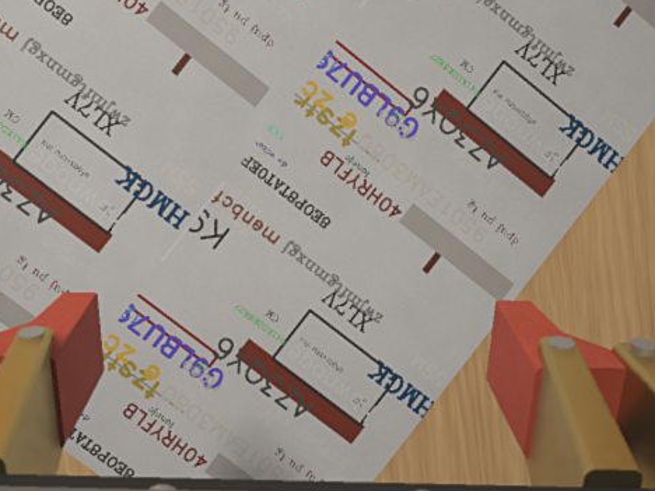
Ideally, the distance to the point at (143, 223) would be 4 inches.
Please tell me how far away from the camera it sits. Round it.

Measured from the camera, the point at (143, 223) is 9 inches away.

